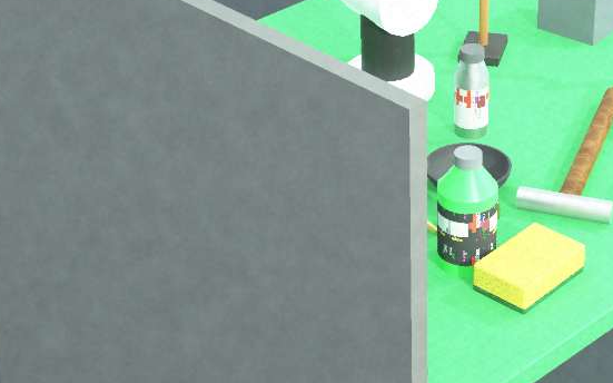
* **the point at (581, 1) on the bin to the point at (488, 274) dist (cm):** 62
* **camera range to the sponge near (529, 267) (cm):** 156
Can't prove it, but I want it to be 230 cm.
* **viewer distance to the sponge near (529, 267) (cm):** 156
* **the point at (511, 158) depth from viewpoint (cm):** 181
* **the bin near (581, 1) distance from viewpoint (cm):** 204
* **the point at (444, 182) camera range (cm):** 158
